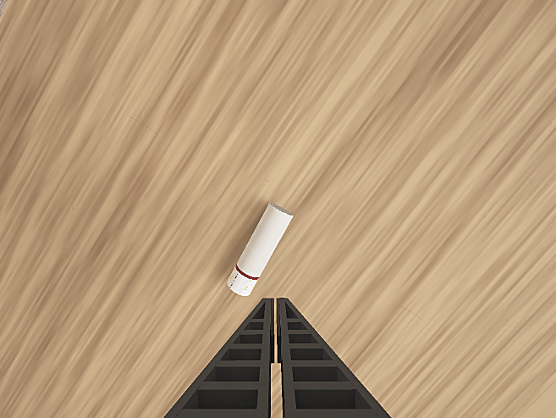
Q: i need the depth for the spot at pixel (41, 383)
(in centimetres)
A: 17.3 centimetres
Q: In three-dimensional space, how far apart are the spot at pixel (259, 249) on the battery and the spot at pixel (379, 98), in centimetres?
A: 9.9 centimetres
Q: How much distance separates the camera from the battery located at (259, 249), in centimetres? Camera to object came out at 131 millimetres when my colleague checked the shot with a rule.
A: 13.1 centimetres
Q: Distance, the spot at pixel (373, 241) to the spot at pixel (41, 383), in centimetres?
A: 20.6 centimetres
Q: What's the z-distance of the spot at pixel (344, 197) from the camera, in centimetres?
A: 14 centimetres
